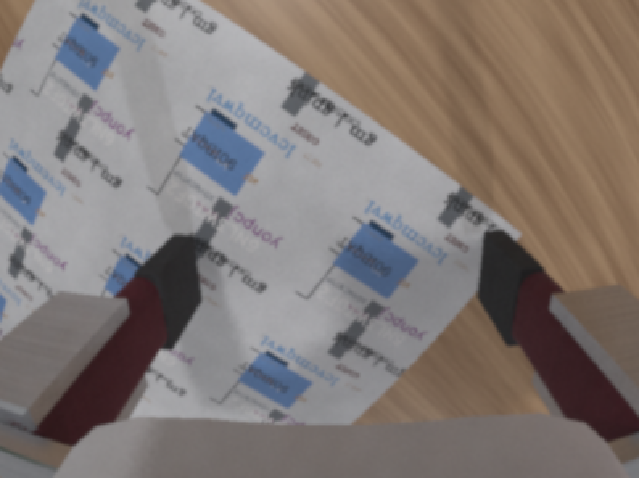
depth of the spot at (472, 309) 0.157 meters.
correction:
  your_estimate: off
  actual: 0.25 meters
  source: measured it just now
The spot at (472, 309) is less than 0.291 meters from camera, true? Yes.
